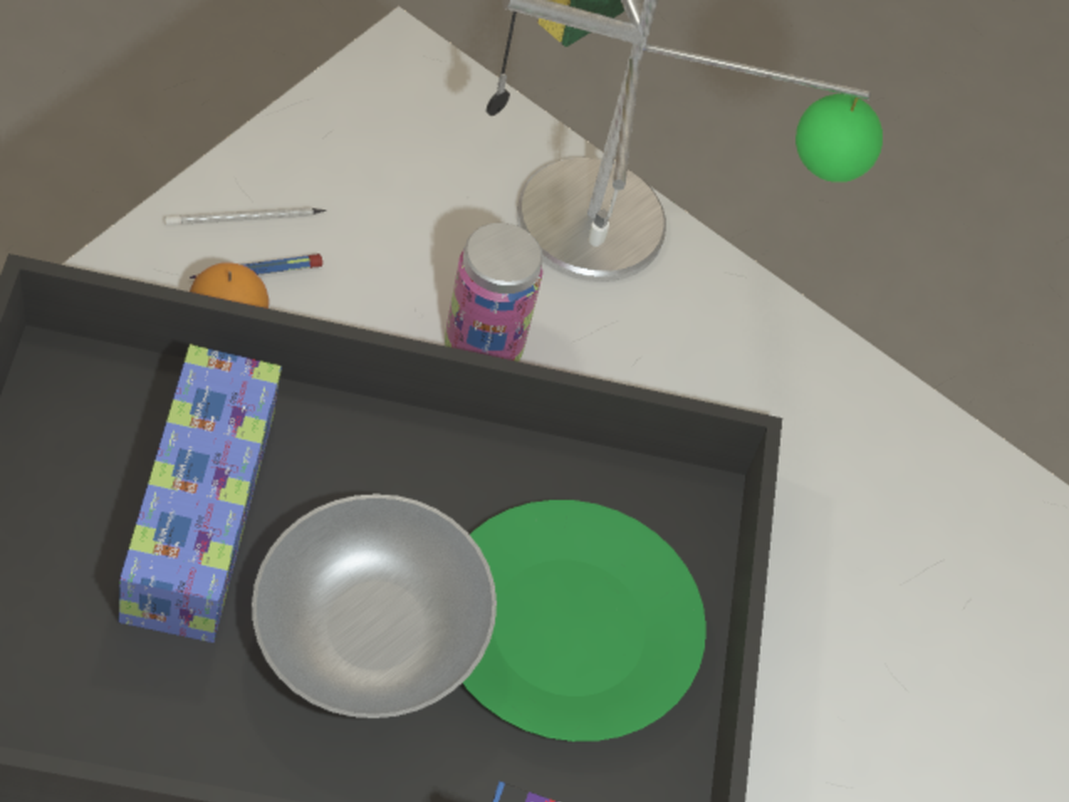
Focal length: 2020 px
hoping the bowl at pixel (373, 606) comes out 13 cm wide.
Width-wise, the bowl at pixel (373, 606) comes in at 17 cm.
